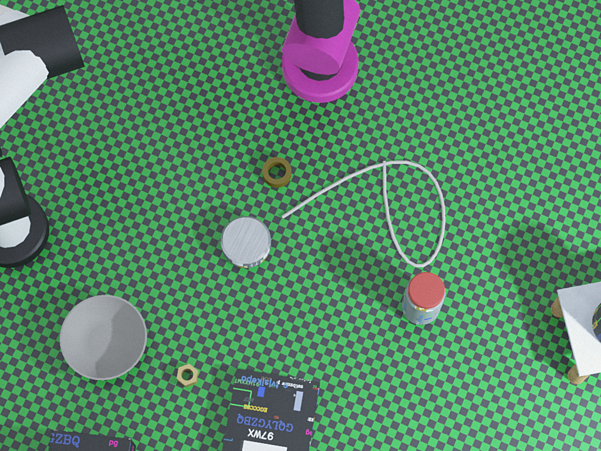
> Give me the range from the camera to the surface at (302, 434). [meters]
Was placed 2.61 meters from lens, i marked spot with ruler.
2.61 meters, as you mentioned.
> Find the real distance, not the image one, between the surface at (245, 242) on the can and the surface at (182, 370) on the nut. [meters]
Straight line: 0.28 meters.
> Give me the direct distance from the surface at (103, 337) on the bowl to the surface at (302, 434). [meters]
0.43 meters
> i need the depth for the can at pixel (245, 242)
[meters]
The depth is 2.71 meters.
